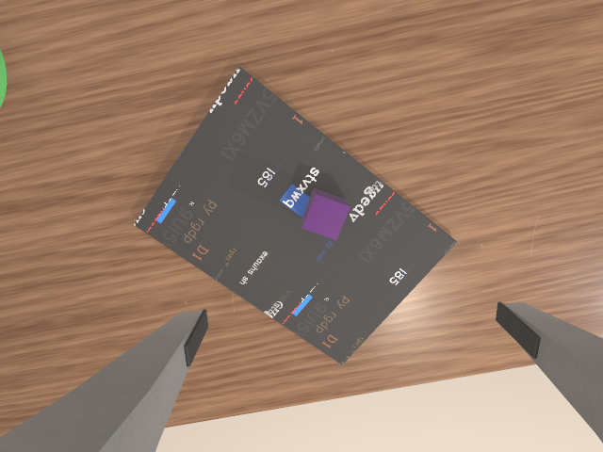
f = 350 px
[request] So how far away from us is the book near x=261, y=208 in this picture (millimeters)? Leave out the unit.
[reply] 260
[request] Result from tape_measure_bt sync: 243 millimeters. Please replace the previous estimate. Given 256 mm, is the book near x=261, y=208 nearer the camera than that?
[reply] Yes.
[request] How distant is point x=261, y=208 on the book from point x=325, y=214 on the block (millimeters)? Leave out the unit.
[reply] 48
